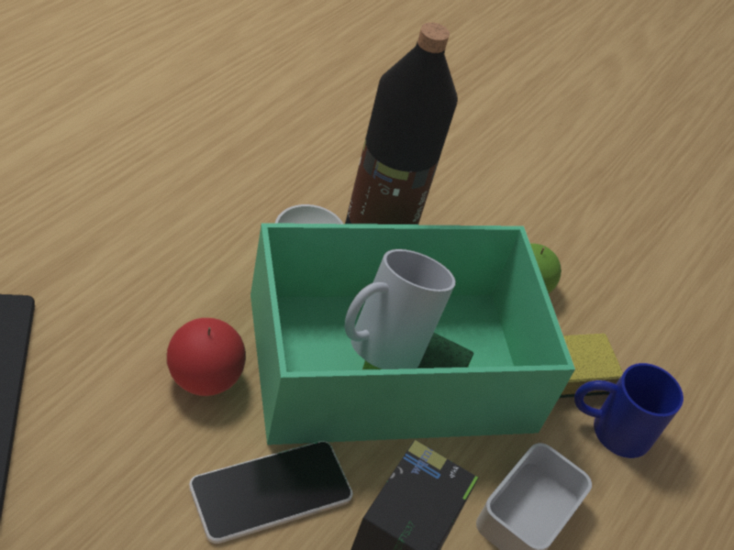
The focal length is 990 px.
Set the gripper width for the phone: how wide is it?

72 millimeters

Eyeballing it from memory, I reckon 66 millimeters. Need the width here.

Around 72 millimeters across.

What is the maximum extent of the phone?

Estimated 149 millimeters.

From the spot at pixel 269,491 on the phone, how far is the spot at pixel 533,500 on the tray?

I get 275 millimeters.

